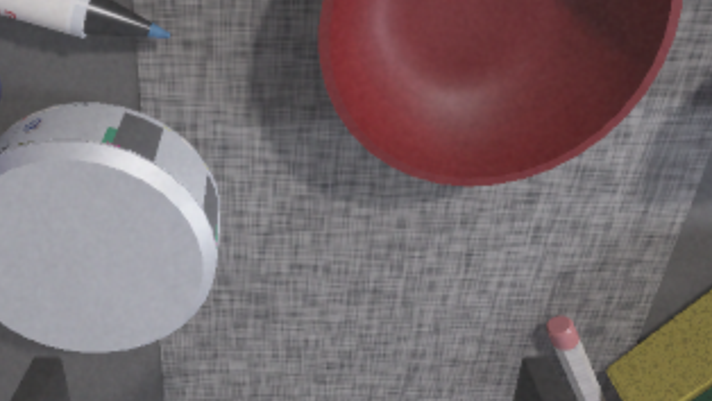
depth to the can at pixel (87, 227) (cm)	19.8
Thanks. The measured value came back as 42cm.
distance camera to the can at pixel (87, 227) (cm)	42
